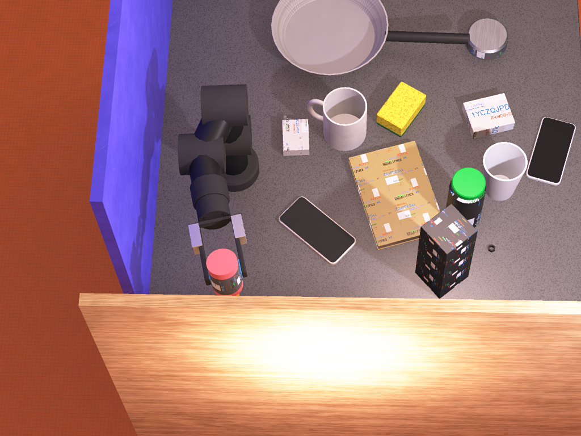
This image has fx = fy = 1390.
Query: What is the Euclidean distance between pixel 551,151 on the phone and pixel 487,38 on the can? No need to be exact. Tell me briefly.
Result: About 0.3 m.
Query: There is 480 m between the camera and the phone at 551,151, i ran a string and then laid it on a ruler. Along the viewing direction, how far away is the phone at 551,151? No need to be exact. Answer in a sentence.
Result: 480 m can't be right. It looks like about 2.8 m.
